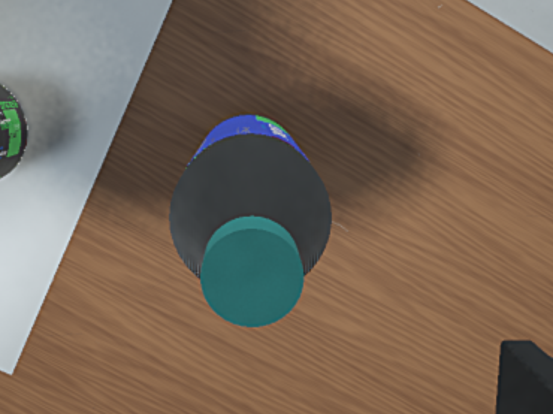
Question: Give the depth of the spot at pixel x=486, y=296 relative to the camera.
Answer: 37.9 centimetres

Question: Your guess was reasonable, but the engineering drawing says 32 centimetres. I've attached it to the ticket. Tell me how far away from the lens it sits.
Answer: 32 centimetres

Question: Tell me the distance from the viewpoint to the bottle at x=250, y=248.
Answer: 12.3 centimetres

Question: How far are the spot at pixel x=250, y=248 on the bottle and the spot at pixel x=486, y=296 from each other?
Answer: 24 centimetres

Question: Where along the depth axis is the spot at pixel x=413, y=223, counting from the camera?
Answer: 30.6 centimetres

